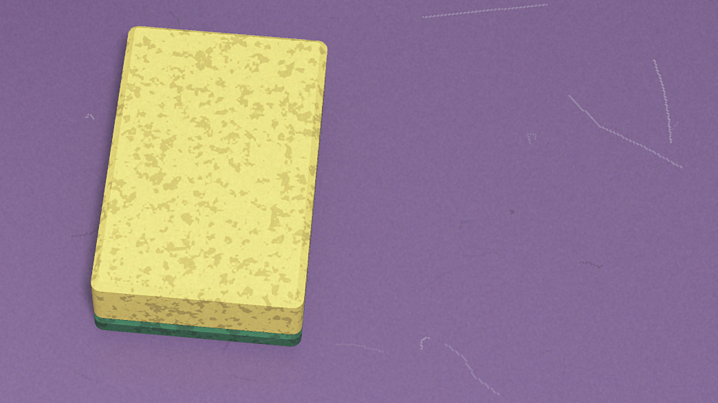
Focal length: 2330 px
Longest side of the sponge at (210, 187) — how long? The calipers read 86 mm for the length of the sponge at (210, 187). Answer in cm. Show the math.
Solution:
Real size ≈ 8.6 cm (as stated)
No estimate is needed, so the answer is 8.6 cm.
